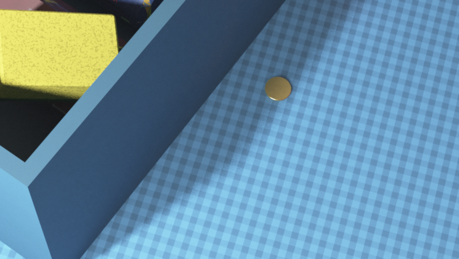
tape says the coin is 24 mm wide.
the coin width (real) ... 24 mm
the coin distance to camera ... 998 mm
